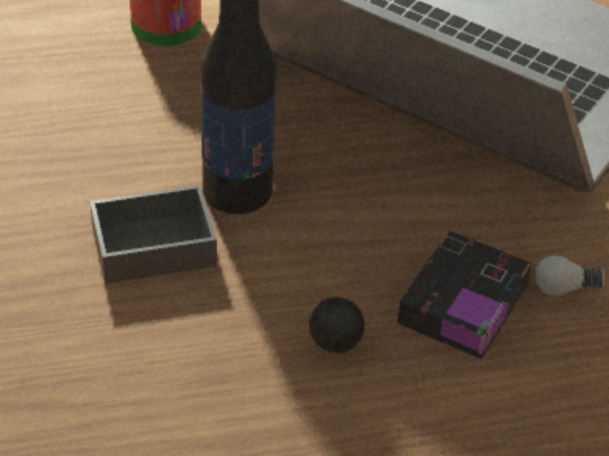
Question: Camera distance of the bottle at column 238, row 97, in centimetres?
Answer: 125

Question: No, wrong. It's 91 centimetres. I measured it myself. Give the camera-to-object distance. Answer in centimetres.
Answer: 91

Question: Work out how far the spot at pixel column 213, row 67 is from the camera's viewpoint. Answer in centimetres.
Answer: 91

